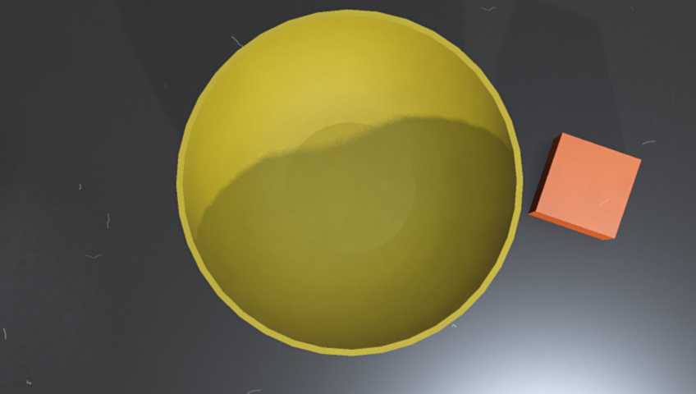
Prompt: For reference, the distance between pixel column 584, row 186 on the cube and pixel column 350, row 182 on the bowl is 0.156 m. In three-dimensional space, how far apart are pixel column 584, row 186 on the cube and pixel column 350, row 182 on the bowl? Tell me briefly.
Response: Based on your figure, 0.156 m.

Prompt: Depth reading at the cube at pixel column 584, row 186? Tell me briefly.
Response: 1.173 m.

